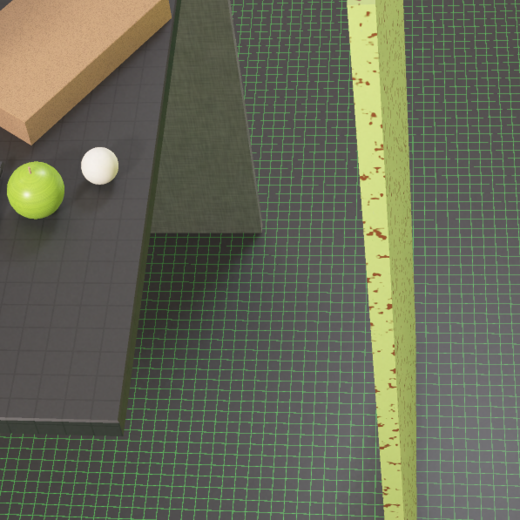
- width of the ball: 4 cm
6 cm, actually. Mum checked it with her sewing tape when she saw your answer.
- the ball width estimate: 6 cm
